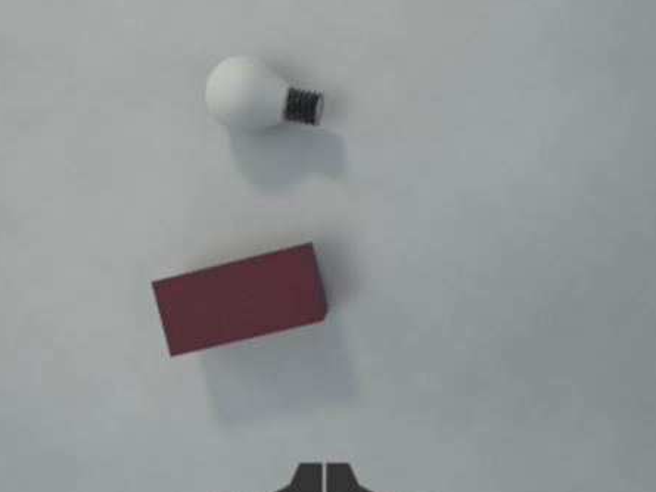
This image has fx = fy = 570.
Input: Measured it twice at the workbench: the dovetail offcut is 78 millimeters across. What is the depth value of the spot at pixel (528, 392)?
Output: 237 millimeters
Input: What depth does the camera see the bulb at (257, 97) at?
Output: 215 millimeters
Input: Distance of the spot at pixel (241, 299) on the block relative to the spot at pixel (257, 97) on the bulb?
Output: 76 millimeters
